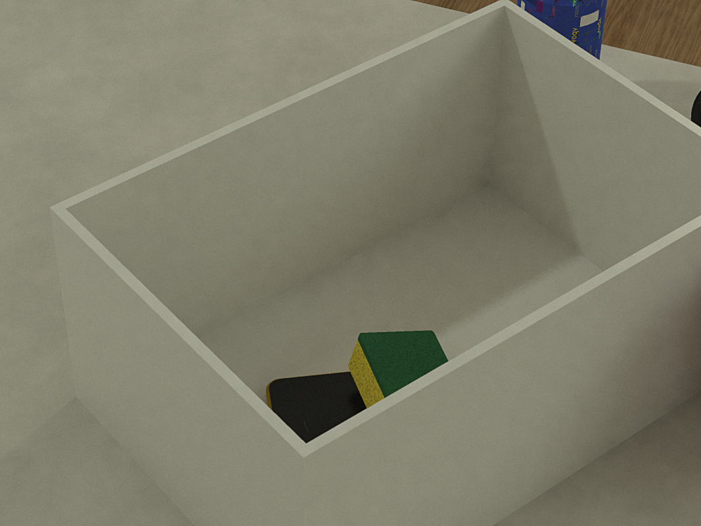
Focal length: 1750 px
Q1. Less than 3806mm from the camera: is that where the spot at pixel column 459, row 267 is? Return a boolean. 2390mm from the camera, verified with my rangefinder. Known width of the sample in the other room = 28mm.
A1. true

